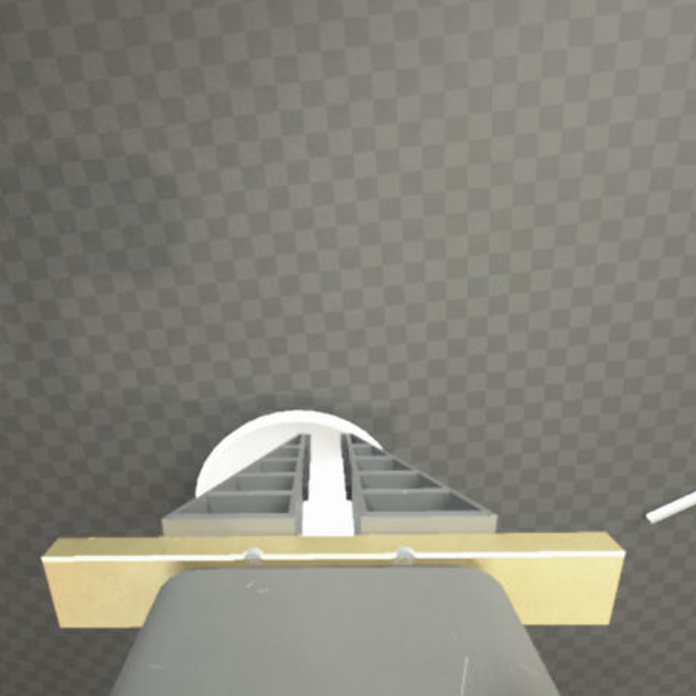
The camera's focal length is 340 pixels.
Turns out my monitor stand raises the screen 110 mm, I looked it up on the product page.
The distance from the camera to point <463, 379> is 163 mm.
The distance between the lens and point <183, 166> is 122 mm.
